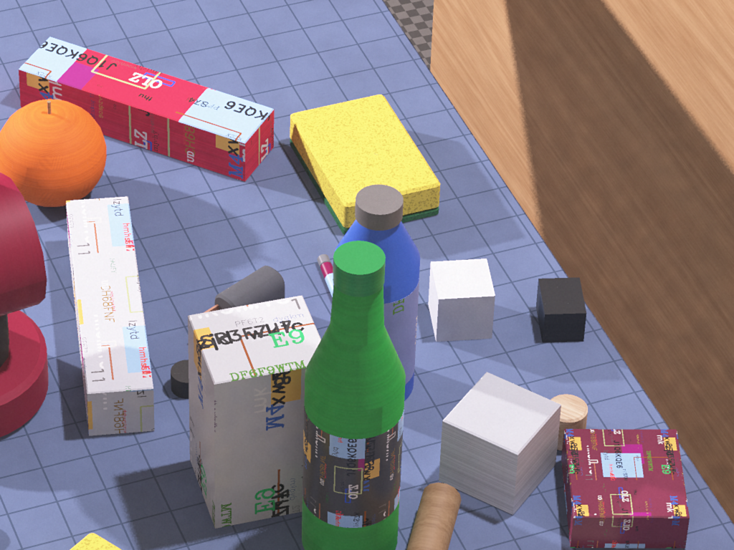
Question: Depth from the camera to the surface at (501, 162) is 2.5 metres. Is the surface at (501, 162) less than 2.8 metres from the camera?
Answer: yes

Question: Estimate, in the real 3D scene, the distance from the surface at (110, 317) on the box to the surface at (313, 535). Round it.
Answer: approx. 0.2 metres

